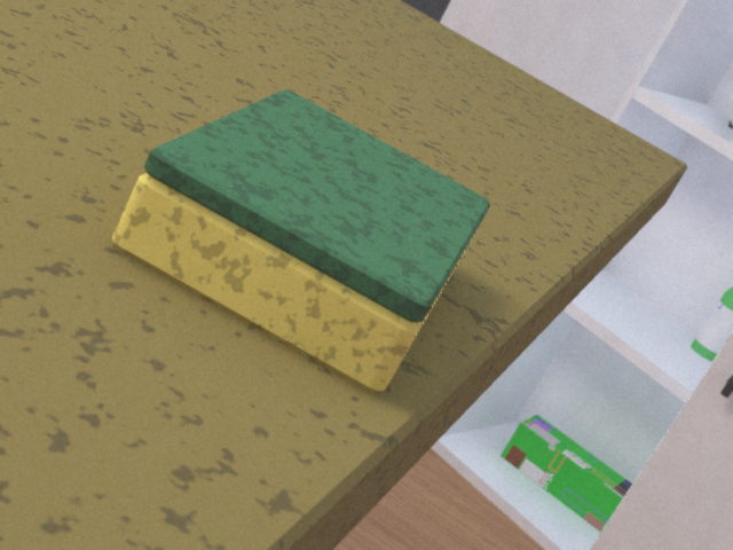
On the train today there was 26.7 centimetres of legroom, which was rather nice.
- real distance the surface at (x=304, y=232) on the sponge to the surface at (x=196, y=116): 14 centimetres.
